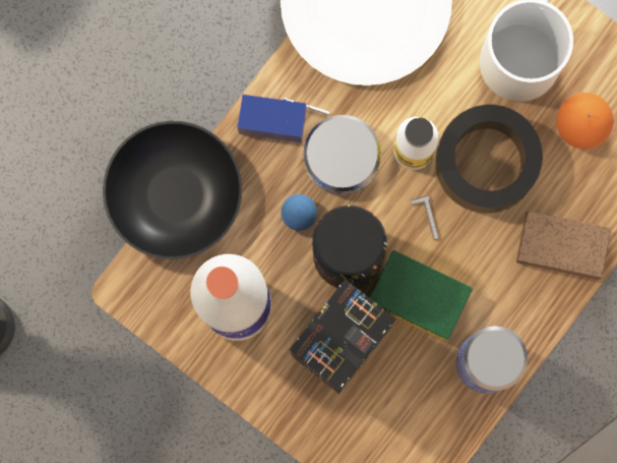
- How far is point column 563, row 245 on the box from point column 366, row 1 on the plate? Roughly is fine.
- 0.3 m
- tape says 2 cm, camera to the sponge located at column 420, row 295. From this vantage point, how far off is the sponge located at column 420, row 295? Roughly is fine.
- It looks closer to 2 m, so I'd double-check that 2 cm.
